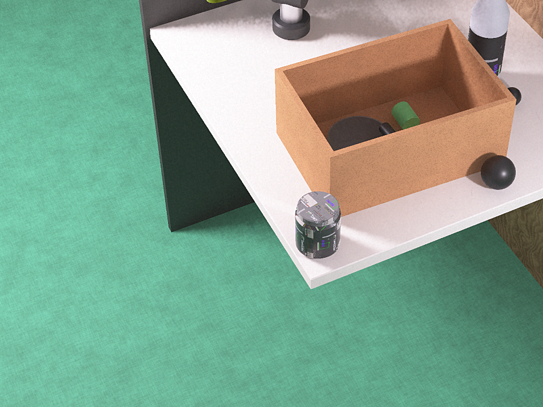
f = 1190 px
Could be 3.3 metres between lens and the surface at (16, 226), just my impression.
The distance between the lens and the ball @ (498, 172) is 2.23 metres.
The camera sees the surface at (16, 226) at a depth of 3.16 metres.
